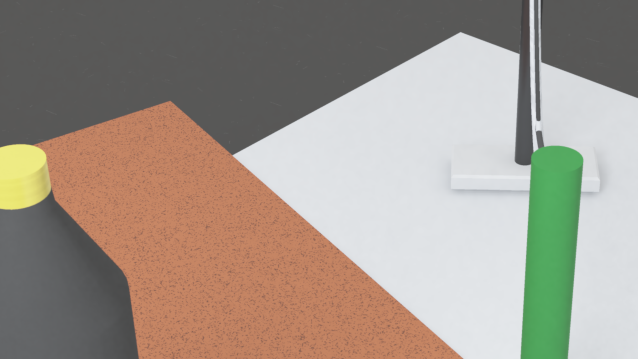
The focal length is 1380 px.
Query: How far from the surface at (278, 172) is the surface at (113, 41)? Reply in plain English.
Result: It comes to 165.2 cm.
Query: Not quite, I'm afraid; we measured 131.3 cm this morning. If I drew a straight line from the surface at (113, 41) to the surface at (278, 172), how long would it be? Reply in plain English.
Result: The answer is 131.3 cm.
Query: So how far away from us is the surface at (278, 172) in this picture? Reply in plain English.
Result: Depth: 95.1 cm.
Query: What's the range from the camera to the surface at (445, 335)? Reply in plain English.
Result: The depth is 79.6 cm.
